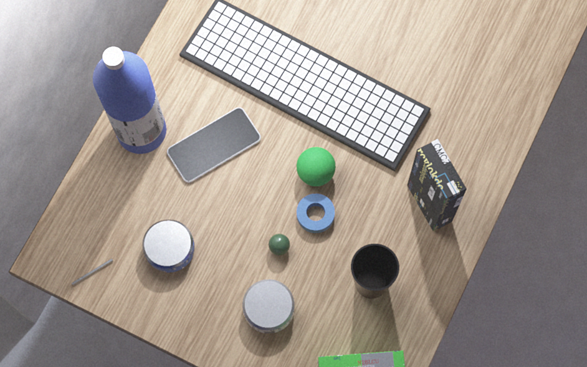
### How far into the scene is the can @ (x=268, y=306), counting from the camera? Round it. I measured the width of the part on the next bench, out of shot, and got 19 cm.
186 cm

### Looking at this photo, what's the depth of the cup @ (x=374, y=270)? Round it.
191 cm

